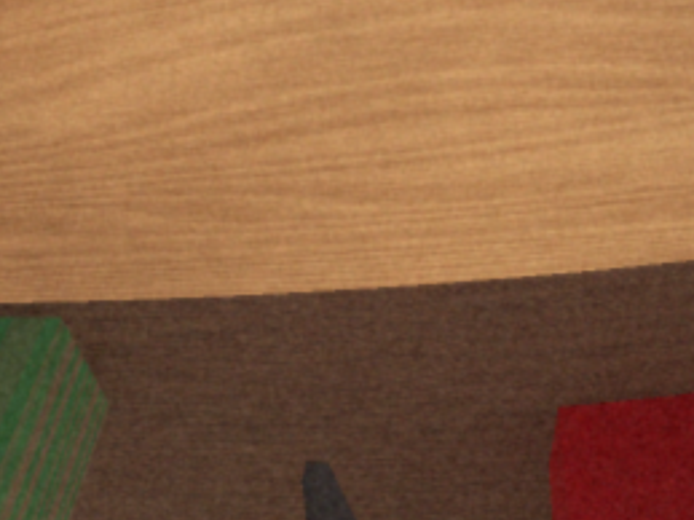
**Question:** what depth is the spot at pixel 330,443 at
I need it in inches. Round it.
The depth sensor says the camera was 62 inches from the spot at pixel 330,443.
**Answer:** 62 inches.

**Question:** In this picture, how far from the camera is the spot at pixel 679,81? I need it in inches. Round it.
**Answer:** 8 inches.

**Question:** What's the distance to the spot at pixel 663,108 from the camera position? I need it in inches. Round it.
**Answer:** 8 inches.

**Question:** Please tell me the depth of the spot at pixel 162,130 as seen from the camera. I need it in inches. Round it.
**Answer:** 9 inches.

